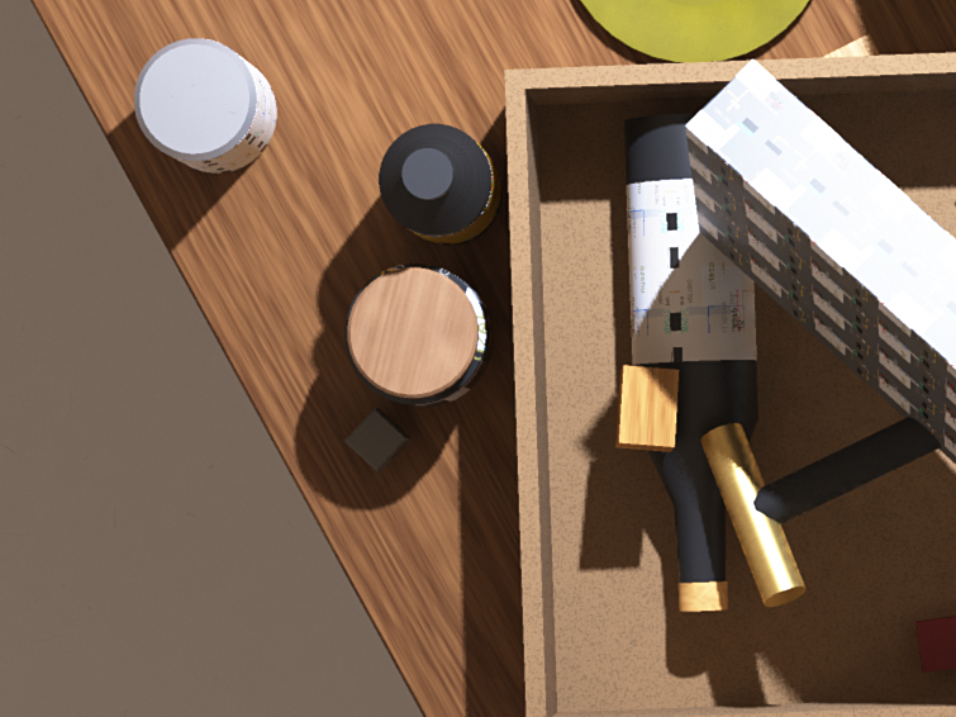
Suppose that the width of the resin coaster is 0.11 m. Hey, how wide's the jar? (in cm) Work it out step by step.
Depth ≈ 277.3 cm
Edges: (348, 311), (489, 358)
Span in pixels = √((489 − 348)² + (358 − 311)²) = 149 px
Focal length ≈ 4600 px
Physical span = depth × span in pixels / focal length = 277.3 × 149 / 4600 = 9.0 cm
